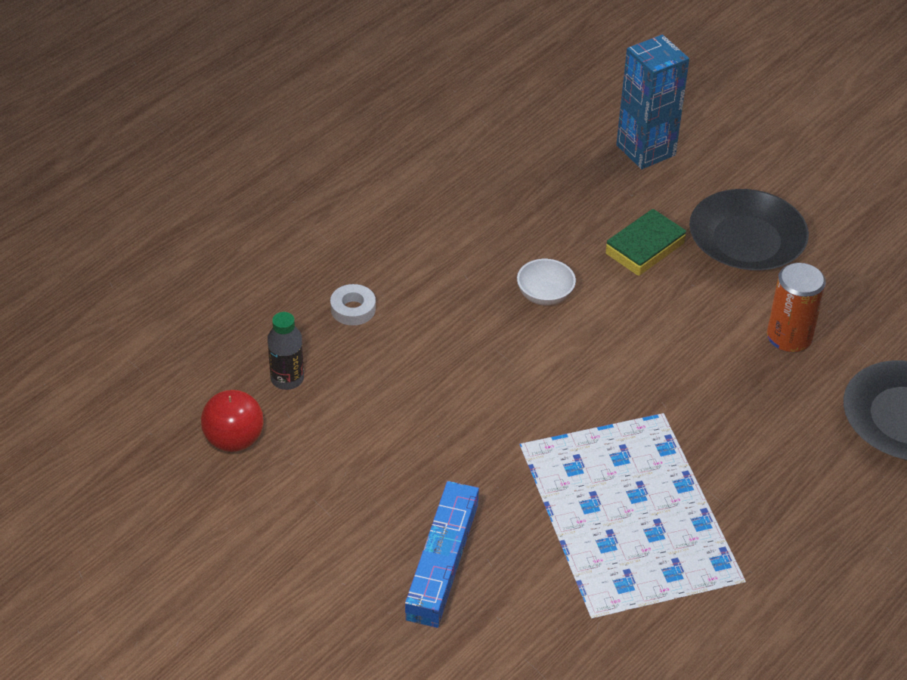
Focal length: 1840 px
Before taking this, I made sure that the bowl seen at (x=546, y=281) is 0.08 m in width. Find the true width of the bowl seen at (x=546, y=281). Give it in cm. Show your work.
True span ≈ 8.0 cm (from the question)
So the width is 8.0 cm.
